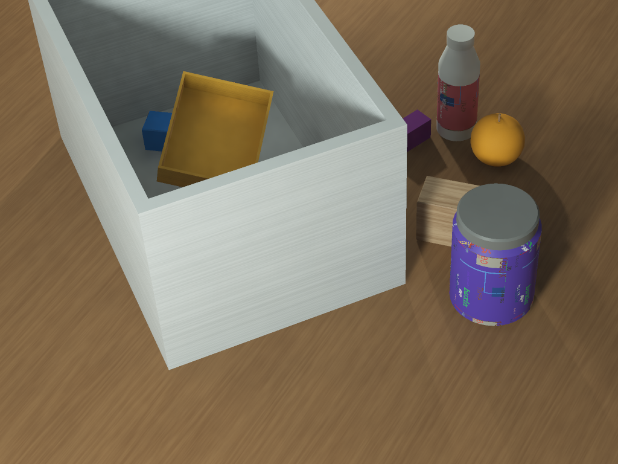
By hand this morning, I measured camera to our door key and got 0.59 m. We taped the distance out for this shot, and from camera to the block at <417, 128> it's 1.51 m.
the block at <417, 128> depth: 1.51 m
